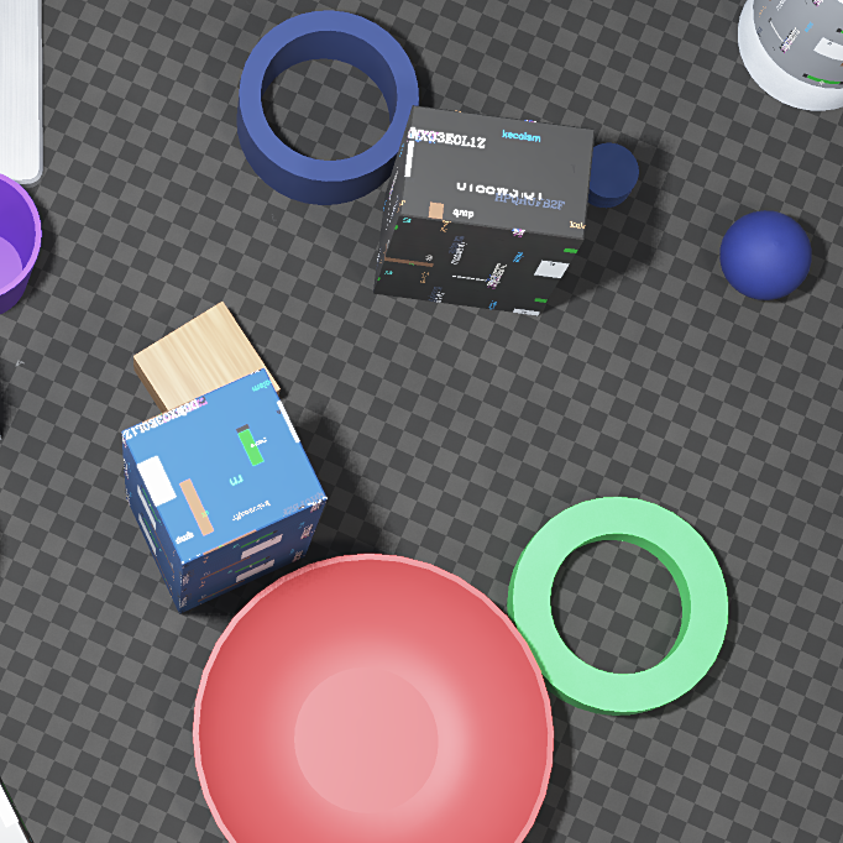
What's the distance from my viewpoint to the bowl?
1.4 metres.
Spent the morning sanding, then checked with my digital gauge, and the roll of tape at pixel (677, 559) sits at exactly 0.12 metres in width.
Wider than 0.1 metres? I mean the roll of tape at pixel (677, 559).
Yes.
